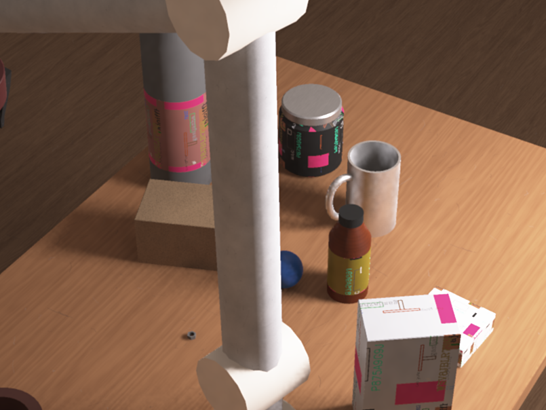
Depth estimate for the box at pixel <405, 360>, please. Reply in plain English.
The depth at the box at pixel <405, 360> is 1.333m.
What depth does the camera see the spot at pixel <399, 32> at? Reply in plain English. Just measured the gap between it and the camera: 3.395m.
Measured from the camera, the spot at pixel <399, 32> is 3.395m away.
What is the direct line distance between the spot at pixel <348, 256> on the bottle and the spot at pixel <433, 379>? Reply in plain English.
The Euclidean distance from the spot at pixel <348, 256> on the bottle to the spot at pixel <433, 379> measures 0.232m.
